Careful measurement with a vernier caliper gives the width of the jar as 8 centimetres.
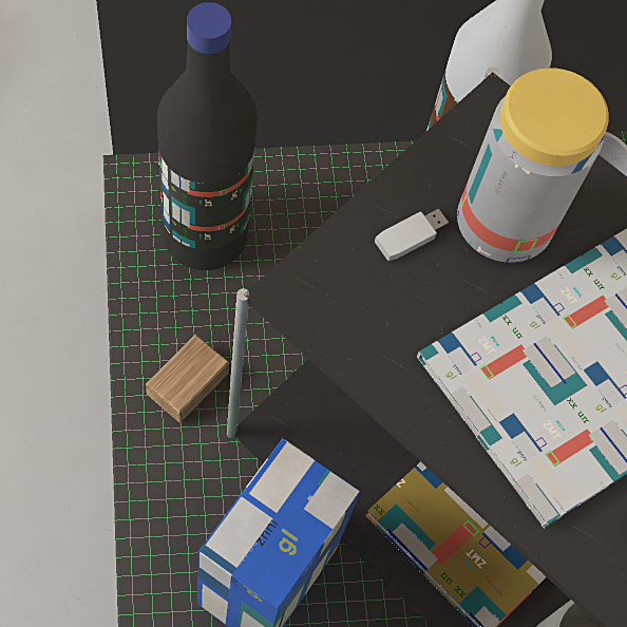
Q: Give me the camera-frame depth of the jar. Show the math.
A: Physical size ~ 8.0 cm (as stated)
Edges: (483, 141), (578, 188)
Size in the image = sqrt((578 - 483)**2 + (188 - 141)**2) = 106 px
Focal length ~ 1260 px
Depth = focal length * physical size / size in the image = 1260 * 8.0 / 106 = 95.1 cm
